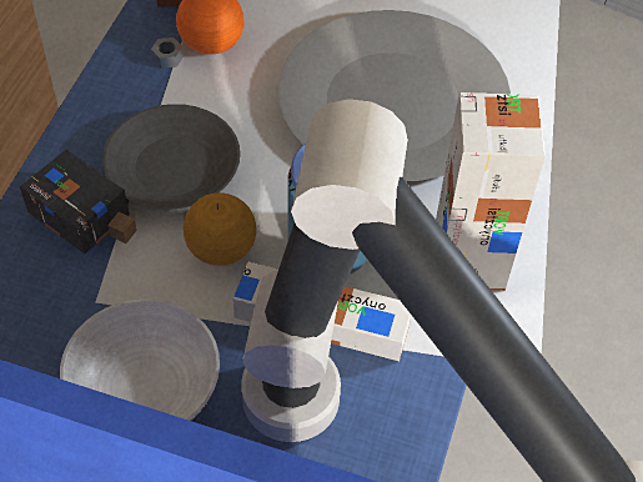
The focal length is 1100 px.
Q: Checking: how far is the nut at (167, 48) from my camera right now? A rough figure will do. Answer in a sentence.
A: Measured from the camera, the nut at (167, 48) is 130 centimetres away.
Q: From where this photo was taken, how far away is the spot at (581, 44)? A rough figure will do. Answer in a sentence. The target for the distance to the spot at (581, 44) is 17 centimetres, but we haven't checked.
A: Seen from the camera, the spot at (581, 44) lies at a depth of 235 centimetres.
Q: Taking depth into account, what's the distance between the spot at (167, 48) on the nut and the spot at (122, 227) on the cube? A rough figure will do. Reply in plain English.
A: Straight-line distance, the spot at (167, 48) on the nut to the spot at (122, 227) on the cube: 27 centimetres.
